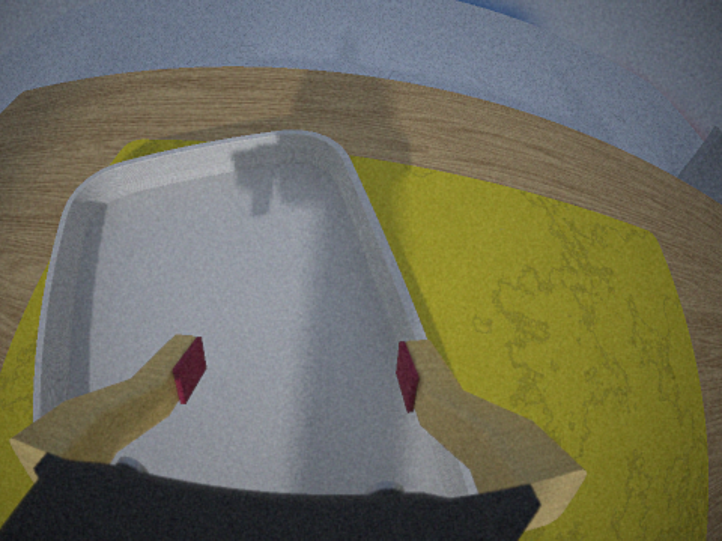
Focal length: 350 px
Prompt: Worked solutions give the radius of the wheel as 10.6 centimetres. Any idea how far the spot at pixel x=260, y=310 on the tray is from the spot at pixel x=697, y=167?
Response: 268.7 centimetres.

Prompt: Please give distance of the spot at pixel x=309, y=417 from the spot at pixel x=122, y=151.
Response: 25.8 centimetres.

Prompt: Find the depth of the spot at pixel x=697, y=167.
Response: 144.1 centimetres.

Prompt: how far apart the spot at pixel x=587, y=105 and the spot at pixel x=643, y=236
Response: 249.1 centimetres.

